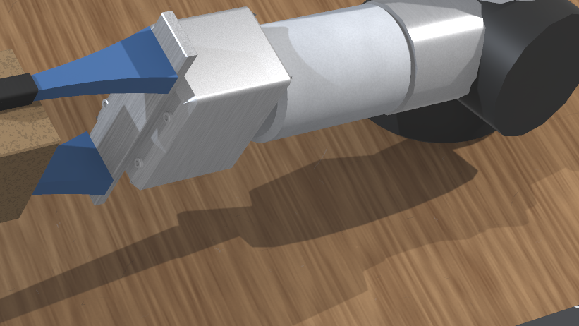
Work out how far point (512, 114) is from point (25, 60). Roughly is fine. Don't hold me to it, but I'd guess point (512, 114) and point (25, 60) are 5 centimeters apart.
25 centimeters
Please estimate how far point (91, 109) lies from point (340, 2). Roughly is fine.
16 centimeters
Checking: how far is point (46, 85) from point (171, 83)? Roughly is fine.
6 centimeters
